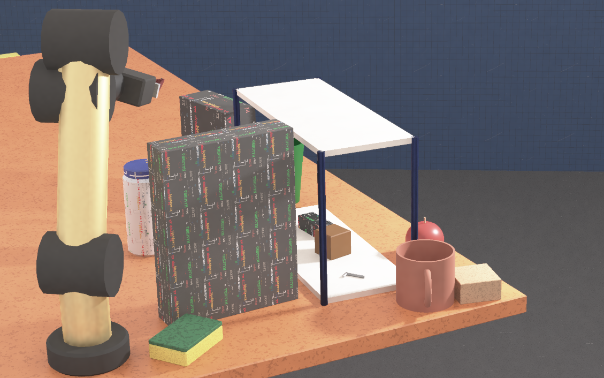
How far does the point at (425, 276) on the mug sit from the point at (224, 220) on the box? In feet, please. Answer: My estimate is 1 foot.
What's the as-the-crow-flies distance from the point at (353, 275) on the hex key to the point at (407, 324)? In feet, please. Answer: The distance is about 0.6 feet.
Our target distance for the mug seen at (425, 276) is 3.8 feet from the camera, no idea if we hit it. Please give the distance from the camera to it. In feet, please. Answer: Estimated at 6.3 feet.
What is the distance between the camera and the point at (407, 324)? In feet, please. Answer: 6.3 feet from the camera.
